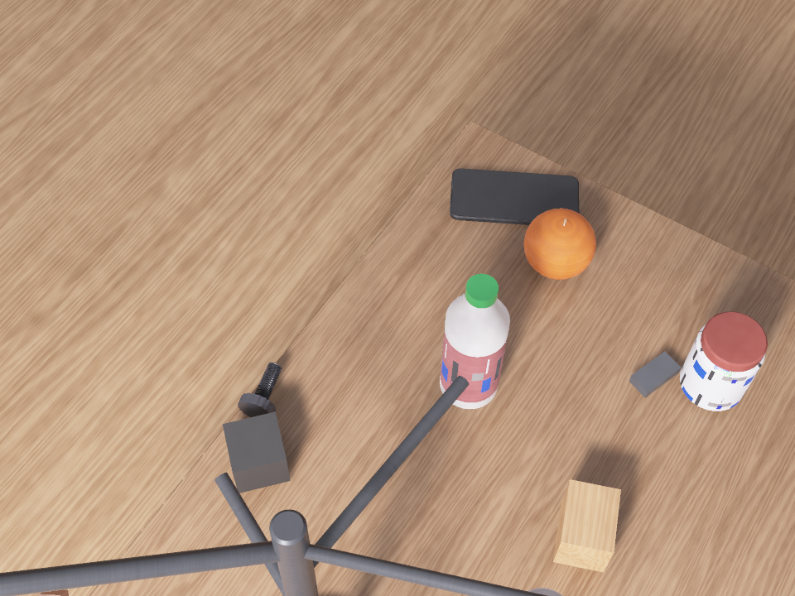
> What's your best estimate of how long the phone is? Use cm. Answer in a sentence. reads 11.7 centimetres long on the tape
The true length of the phone, not its pixel size, is 11.7 centimetres.
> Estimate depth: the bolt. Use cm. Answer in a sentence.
The bolt is at a depth of 90.2 centimetres.
